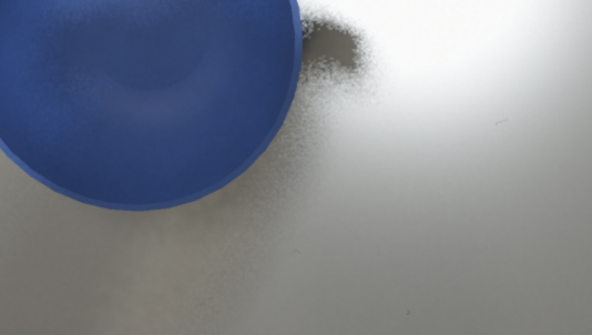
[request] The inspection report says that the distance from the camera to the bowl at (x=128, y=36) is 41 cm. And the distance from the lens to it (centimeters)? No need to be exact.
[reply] It's 41 cm away.
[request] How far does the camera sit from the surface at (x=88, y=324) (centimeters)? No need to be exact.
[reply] 46 cm.
